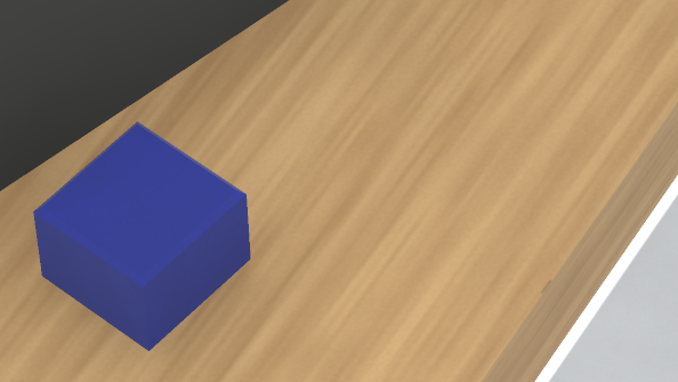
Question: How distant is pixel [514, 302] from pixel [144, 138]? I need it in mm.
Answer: 79 mm

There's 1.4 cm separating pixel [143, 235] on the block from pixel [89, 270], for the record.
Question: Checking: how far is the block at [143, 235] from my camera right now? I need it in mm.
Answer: 754 mm

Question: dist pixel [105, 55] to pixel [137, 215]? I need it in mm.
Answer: 46 mm

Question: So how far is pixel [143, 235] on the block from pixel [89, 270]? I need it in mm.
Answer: 14 mm

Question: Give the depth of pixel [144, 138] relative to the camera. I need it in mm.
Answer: 770 mm

